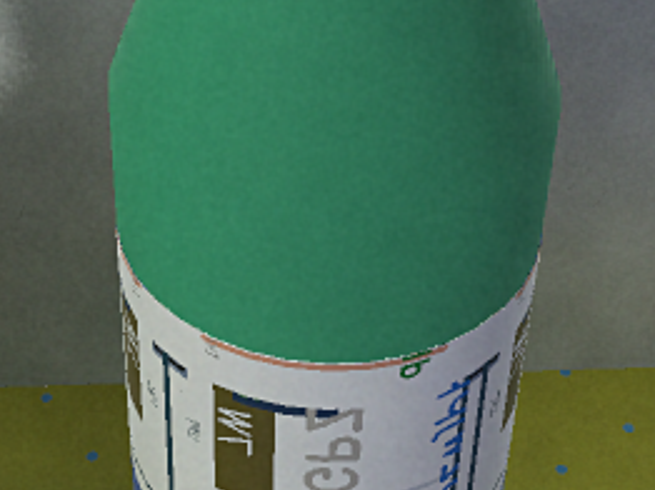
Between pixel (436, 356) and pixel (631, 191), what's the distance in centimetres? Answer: 13.1 centimetres
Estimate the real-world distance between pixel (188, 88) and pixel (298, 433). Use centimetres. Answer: 5.2 centimetres
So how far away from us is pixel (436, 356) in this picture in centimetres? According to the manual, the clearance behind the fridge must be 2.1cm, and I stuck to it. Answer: 21.1 centimetres
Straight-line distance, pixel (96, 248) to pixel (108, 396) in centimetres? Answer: 4.1 centimetres
